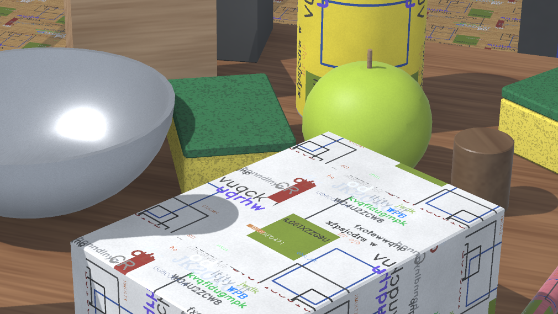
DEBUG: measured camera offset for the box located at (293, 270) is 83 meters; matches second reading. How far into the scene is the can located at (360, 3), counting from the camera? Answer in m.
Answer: Approximately 0.745 meters.
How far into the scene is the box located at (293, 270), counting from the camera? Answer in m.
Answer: I think there's been a mix-up: it looks like 0.528 meters, not 83 meters.
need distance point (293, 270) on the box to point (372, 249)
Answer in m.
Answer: Approximately 0.036 meters.
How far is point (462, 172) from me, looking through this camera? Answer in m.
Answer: Approximately 0.694 meters.
